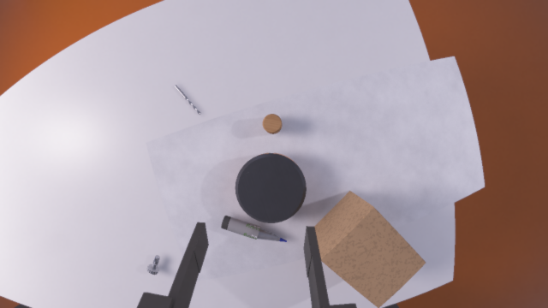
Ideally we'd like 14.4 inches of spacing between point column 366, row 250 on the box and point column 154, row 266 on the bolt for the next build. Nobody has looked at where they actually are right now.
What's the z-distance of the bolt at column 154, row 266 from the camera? 12.8 inches
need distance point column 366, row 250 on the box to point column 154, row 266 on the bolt 11.7 inches
